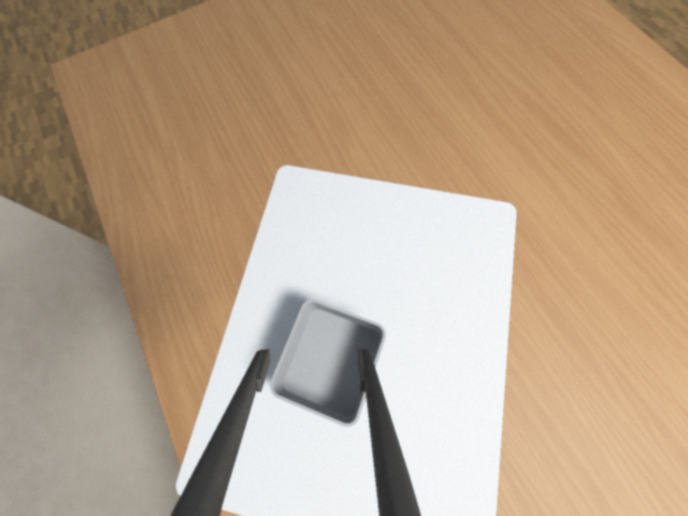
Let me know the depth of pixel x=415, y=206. 17.8 inches.
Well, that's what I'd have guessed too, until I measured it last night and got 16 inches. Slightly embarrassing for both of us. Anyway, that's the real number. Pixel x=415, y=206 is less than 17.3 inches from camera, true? Yes.
